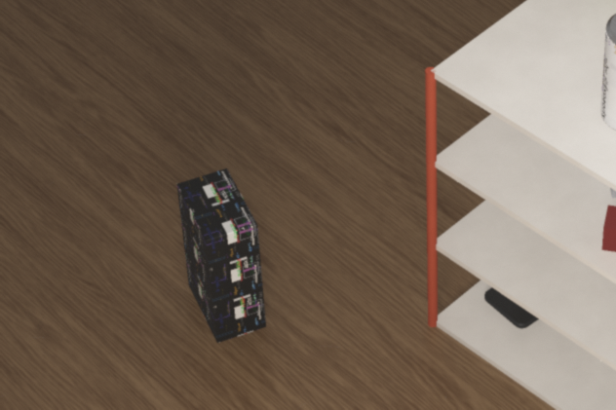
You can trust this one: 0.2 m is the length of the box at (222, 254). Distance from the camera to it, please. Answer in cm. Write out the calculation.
Actual span = 20.0 cm, as given
Edge pixels: (213, 173), (232, 337)
Apparent span = sqrt((232 - 213)^2 + (337 - 173)^2) = 165 px
Focal length: about 2270 px
Depth = focal length * actual span / apparent span = 2270 * 20.0 / 165 = 275.2 cm
